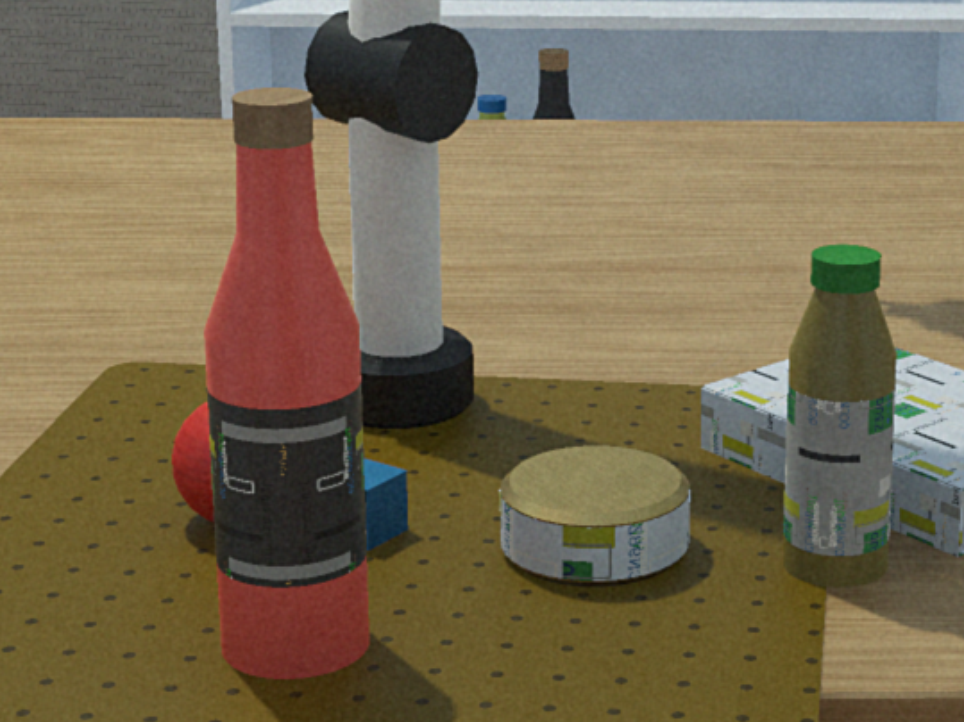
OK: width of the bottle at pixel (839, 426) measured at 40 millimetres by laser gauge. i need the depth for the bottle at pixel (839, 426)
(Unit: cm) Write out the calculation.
Real span ≈ 4.0 cm (given)
Edge pixels: (788, 414), (893, 418)
Span in the image = sqrt((893 - 788)^2 + (418 - 414)^2) = 105 px
Focal length ≈ 2210 px
Distance from the camera = focal length * real span / span in the image = 2210 * 4.0 / 105 = 84.2 cm
